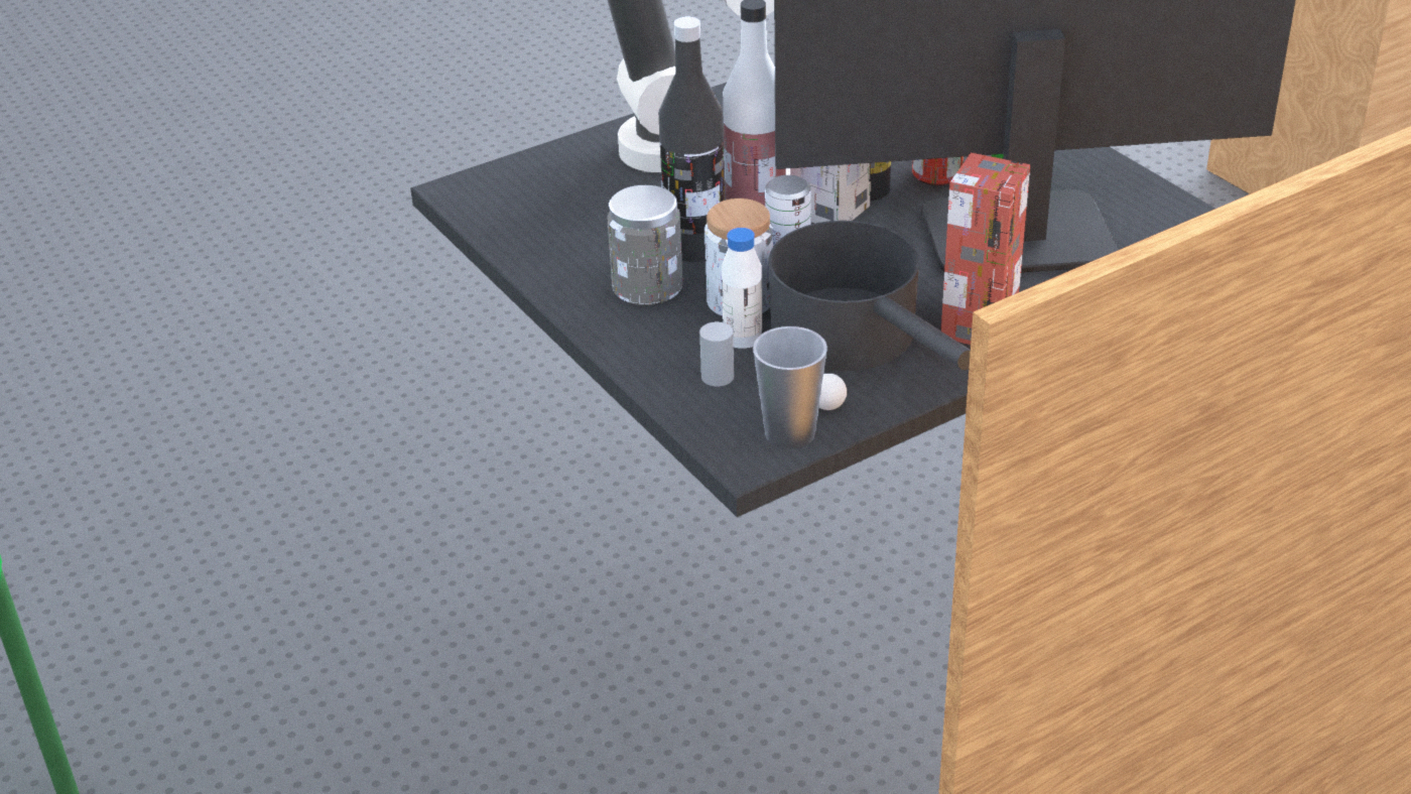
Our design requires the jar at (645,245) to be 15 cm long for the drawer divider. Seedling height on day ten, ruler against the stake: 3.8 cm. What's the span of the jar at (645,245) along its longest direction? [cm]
14

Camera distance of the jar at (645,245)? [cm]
215

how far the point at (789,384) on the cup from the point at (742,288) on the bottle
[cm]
20

